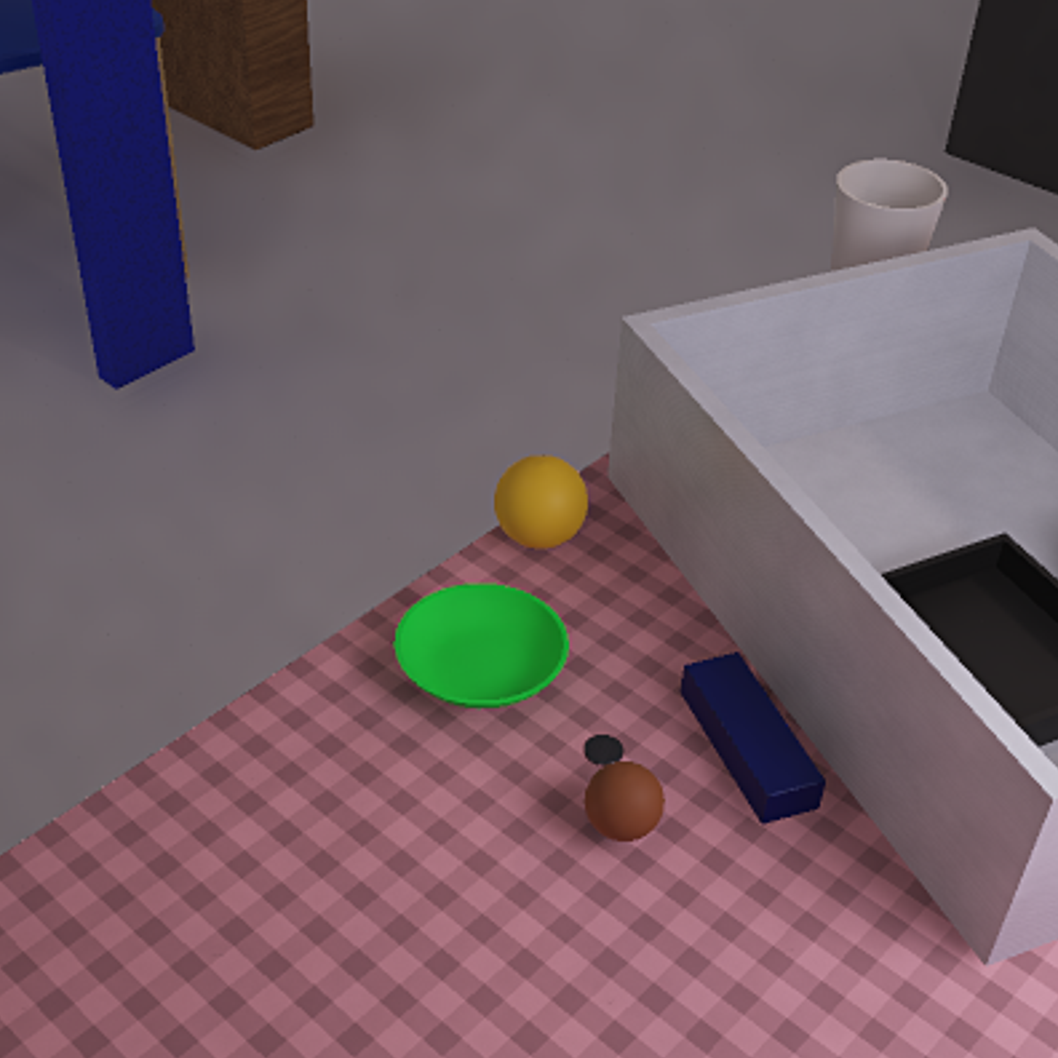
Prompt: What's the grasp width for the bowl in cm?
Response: Around 9.5 cm.

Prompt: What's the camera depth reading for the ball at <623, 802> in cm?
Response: Around 74.4 cm.

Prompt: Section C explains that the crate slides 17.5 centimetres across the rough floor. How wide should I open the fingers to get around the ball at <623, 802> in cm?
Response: Around 3.8 cm.

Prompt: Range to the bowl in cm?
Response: Around 86.8 cm.

